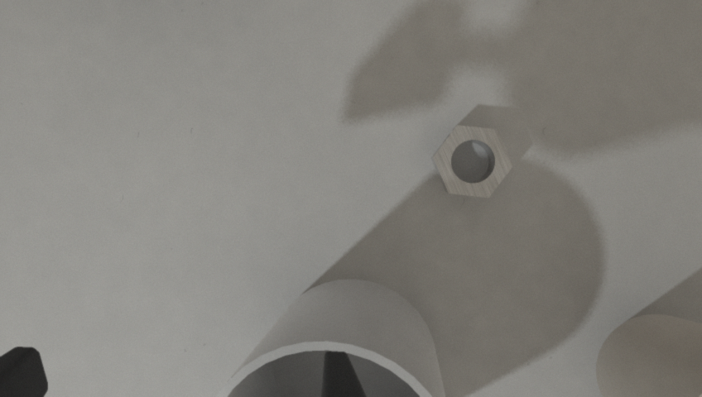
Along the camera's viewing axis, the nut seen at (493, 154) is 24 centimeters out.
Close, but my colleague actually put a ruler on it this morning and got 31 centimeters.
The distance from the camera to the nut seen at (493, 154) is 31 centimeters.
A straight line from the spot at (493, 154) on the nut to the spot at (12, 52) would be 33.2 centimeters long.
